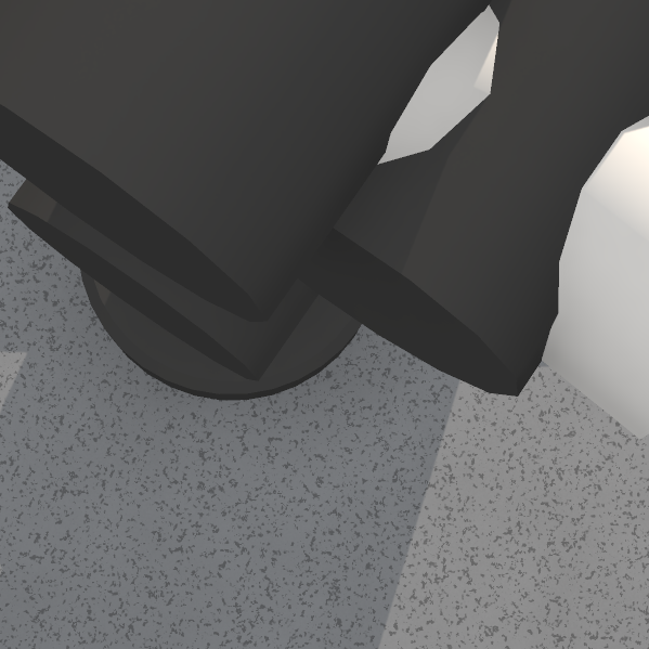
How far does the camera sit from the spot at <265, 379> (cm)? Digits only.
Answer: 52
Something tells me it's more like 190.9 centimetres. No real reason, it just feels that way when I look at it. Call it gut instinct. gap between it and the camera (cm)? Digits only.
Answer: 52
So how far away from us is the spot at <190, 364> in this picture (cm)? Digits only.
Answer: 51.9
